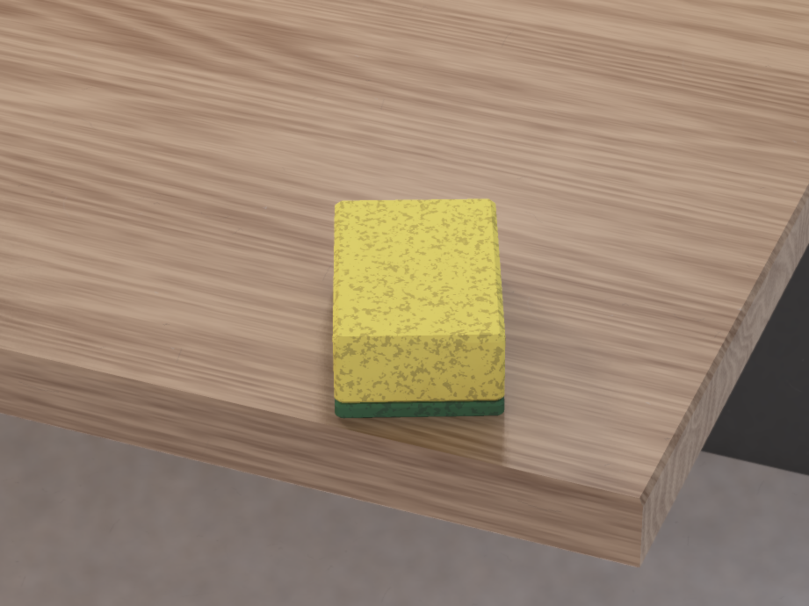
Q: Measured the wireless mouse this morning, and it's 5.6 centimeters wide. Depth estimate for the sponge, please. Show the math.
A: True size ≈ 5.9 cm
Edge pixels: (333, 309), (503, 307)
Apparent size = √((503 − 333)² + (309 − 307)²) = 170 px
Focal length ≈ 2830 px
Depth = focal length × true size / apparent size = 2830 × 5.9 / 170 = 98.2 cm
